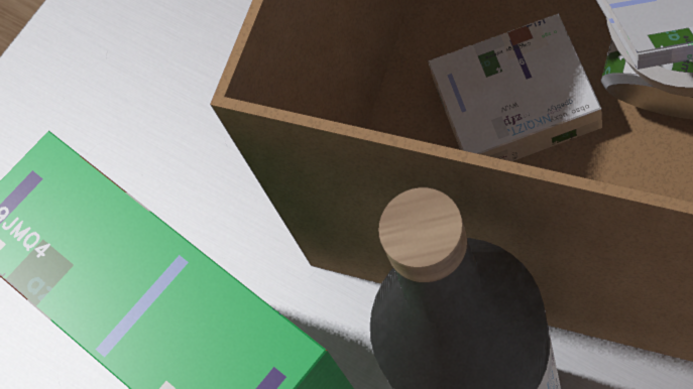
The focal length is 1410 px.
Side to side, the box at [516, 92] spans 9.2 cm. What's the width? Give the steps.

True size ≈ 9.2 cm (as stated)
Answer: 9.2 cm
